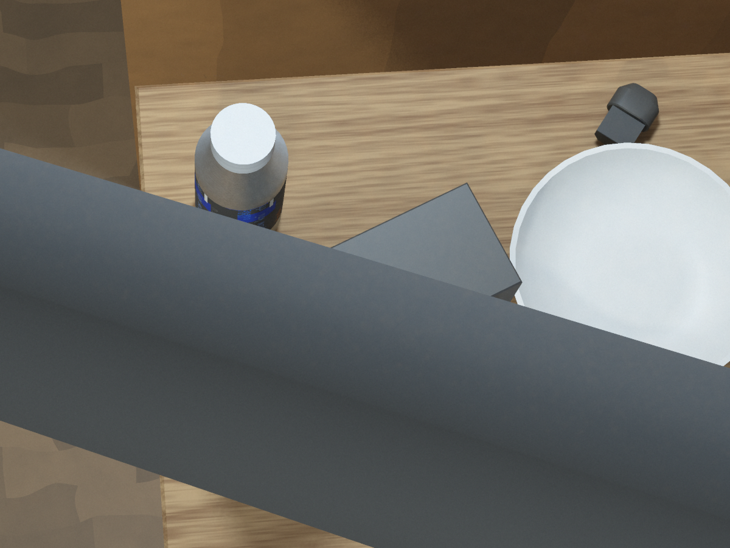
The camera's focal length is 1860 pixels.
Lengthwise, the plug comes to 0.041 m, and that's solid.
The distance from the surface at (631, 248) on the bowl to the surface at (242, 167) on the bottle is 0.263 m.
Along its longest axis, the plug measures 0.041 m.
